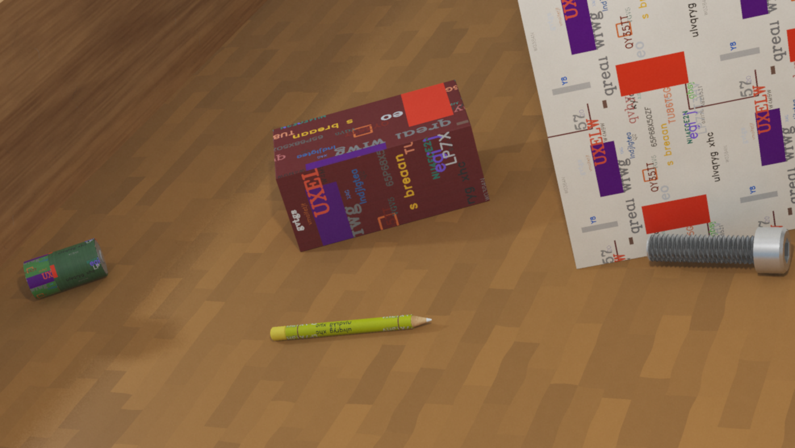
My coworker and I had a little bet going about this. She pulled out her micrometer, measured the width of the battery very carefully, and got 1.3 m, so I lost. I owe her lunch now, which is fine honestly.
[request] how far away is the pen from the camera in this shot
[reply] 39 inches.
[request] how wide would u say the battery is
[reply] I think there's been a mix-up: it looks like 1.3 inches, not 1.3 m.
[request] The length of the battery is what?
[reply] 2.5 inches.
